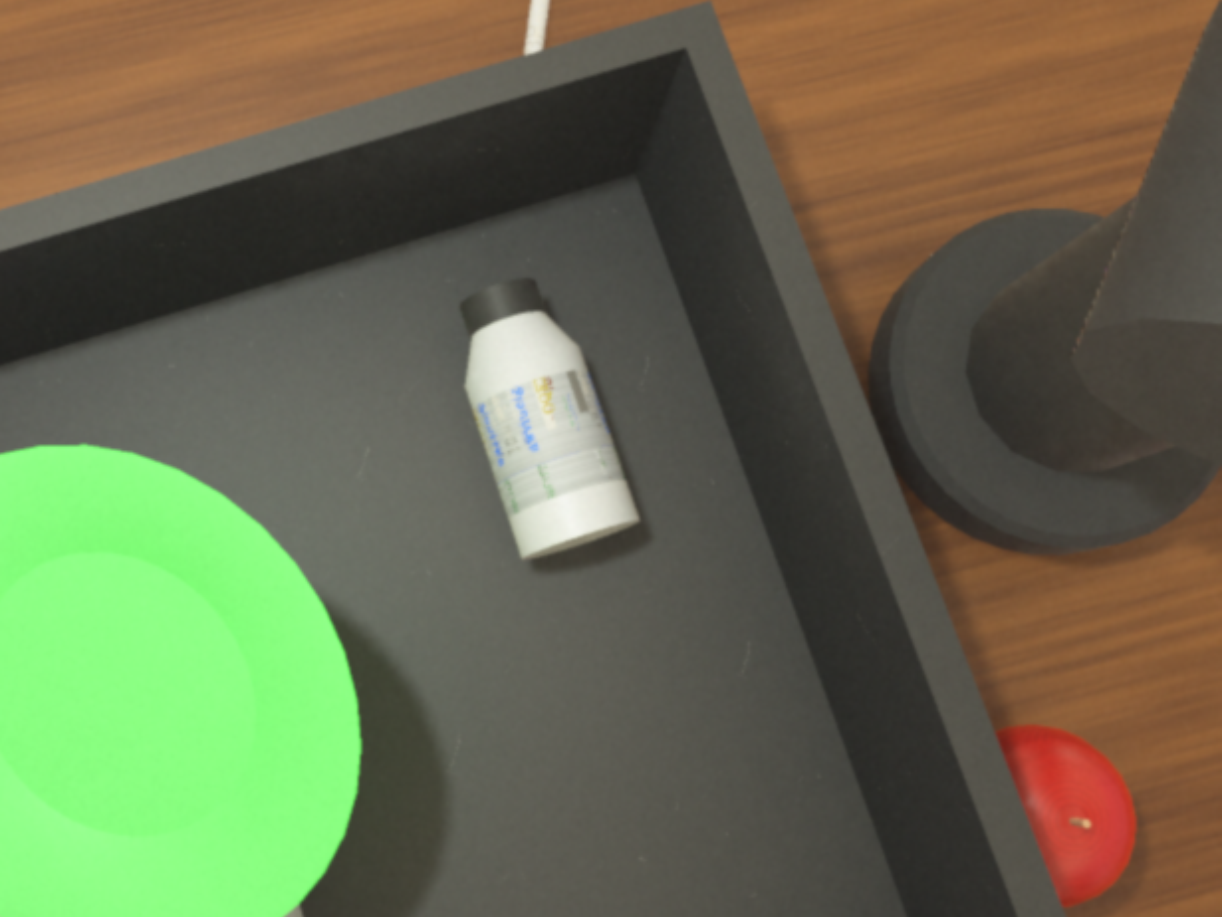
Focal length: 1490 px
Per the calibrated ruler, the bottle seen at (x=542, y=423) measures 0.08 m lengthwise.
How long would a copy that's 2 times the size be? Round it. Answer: 0.16 m
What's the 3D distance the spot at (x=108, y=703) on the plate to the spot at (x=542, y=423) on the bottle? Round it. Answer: 0.14 m
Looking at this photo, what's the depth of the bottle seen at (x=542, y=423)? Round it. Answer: 0.43 m
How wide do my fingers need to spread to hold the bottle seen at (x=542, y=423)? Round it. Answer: 0.04 m
